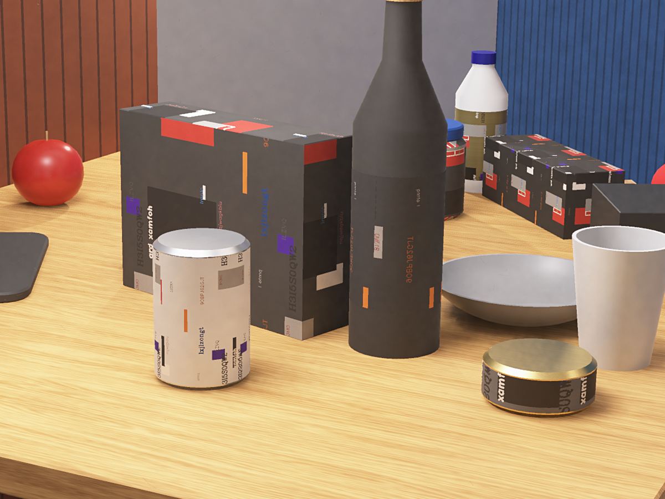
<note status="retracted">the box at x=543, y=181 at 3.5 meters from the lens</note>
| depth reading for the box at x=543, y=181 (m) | 1.61 |
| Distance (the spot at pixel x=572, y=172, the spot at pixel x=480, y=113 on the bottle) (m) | 0.23 |
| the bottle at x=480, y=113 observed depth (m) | 1.76 |
